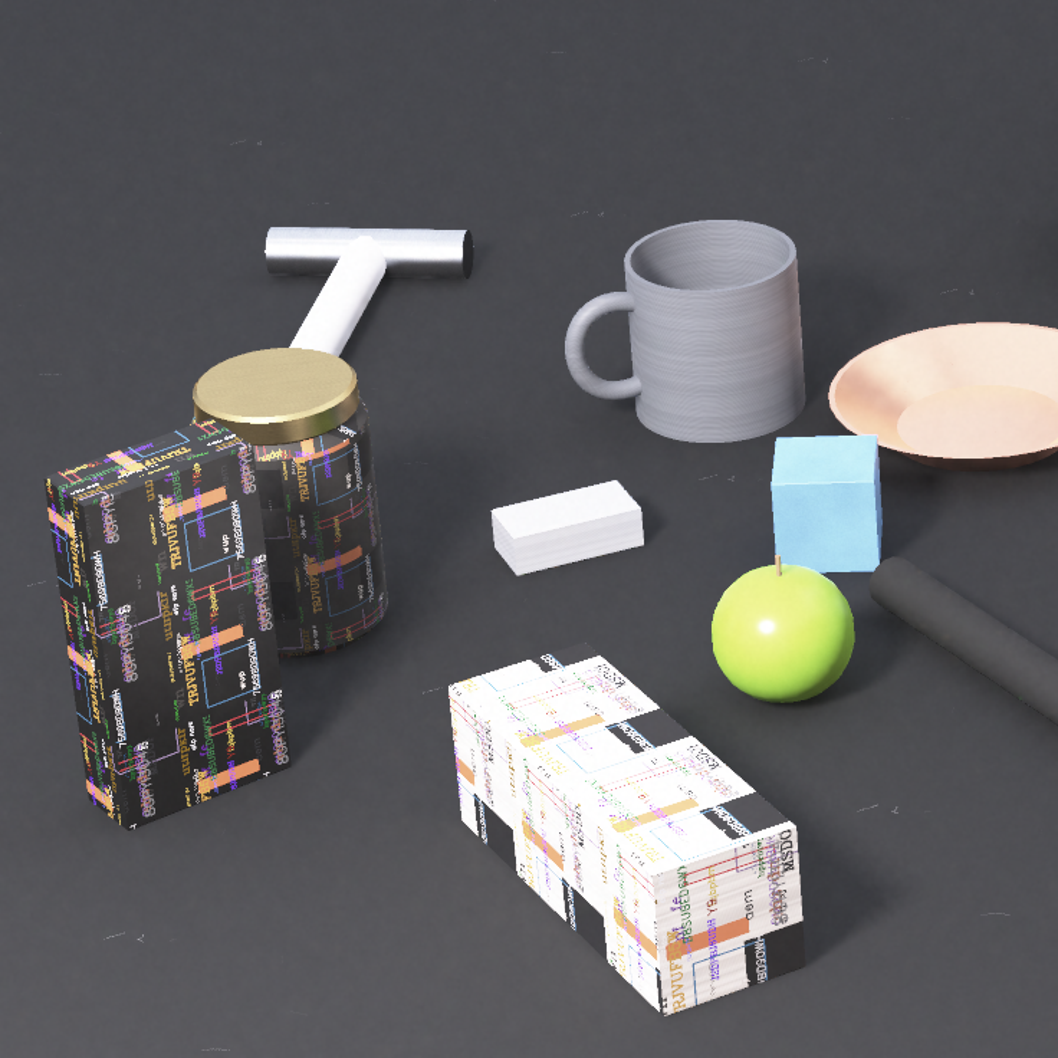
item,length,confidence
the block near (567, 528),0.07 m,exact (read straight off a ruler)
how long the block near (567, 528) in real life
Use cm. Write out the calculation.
Real size ≈ 7.0 cm (your figure)
So the length is 7.0 cm.
